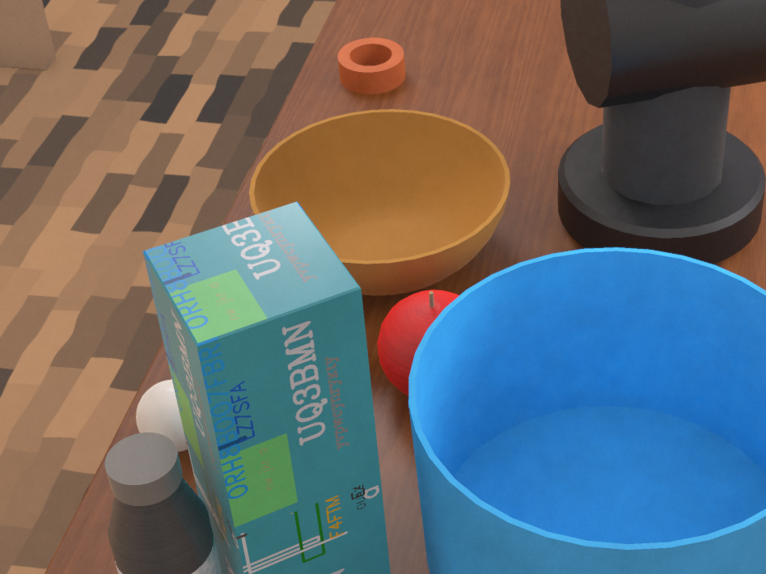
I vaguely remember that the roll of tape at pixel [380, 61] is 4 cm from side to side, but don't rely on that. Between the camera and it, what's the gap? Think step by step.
Actual span ≈ 4.8 cm
Edge pixels: (339, 65), (404, 65)
Span in the image = 404 - 339 = 65 px
Focal length ≈ 1430 px
Distance from the camera = focal length × actual span / span in the image = 1430 × 4.8 / 65 = 105.6 cm
